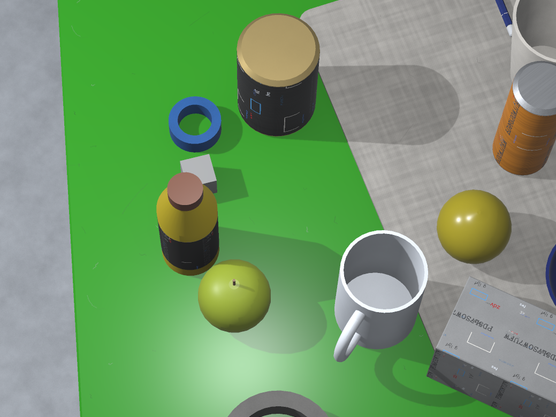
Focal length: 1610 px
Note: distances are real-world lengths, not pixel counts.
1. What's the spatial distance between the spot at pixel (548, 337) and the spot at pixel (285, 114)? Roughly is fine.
Going straight from the spot at pixel (548, 337) to the spot at pixel (285, 114) covers 1ft.
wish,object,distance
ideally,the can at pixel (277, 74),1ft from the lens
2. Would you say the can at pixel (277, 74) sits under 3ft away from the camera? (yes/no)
no
